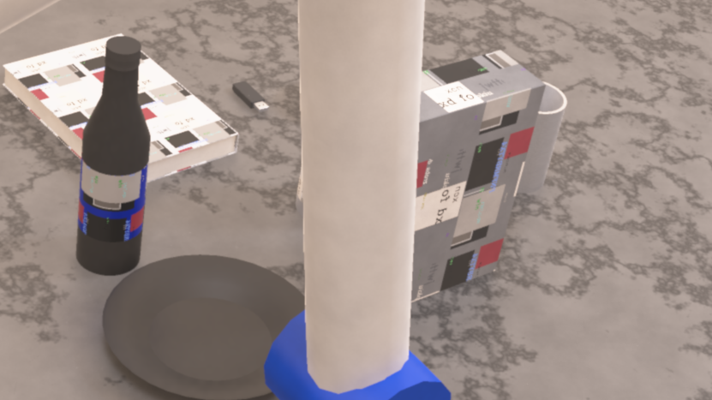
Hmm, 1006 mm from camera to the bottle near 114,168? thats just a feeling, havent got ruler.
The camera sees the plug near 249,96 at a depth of 1672 mm.
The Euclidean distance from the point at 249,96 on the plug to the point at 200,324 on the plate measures 380 mm.
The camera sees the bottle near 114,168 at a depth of 1335 mm.
